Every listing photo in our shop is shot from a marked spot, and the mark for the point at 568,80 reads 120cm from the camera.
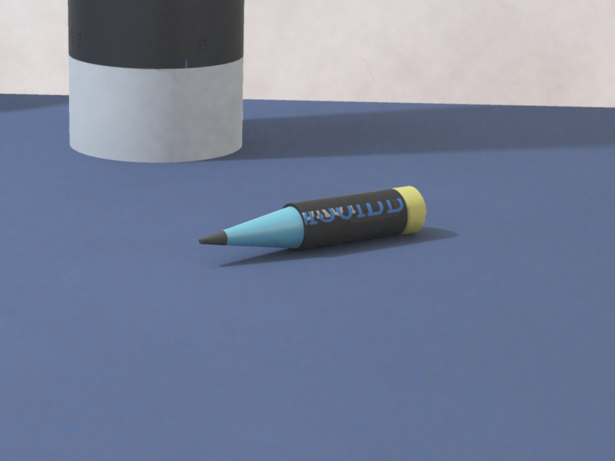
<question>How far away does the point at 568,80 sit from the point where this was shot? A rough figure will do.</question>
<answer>120cm</answer>
